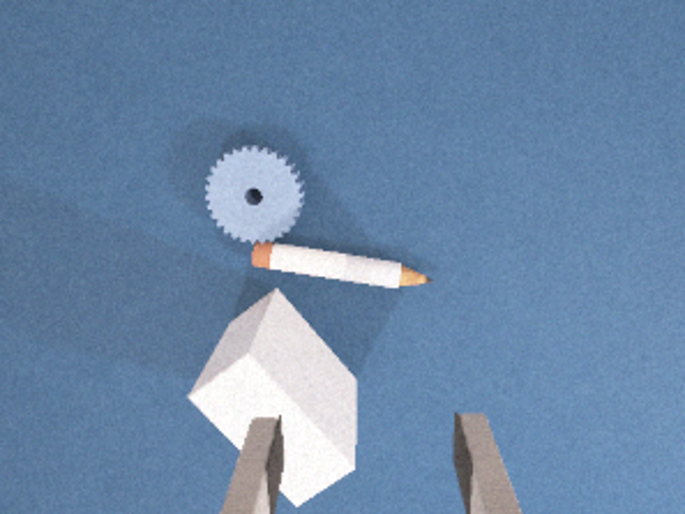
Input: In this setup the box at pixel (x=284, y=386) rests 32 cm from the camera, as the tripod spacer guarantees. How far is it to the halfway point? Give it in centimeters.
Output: 16
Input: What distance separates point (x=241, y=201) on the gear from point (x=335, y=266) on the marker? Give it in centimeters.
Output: 8
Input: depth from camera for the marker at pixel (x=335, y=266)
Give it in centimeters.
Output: 39
